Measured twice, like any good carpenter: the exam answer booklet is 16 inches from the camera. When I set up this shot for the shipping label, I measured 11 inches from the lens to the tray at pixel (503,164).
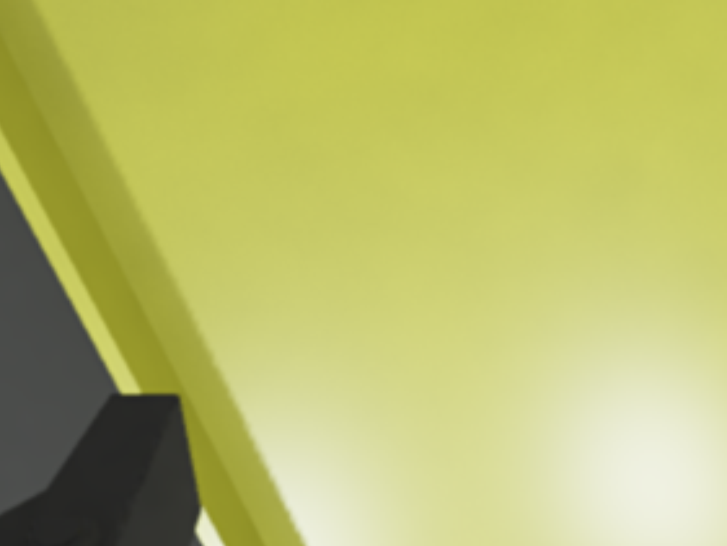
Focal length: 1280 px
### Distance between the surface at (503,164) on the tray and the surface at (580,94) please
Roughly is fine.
1 inch

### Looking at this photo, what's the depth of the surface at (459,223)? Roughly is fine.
11 inches

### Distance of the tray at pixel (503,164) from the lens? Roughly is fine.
11 inches

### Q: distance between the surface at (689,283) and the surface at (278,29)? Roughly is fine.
4 inches

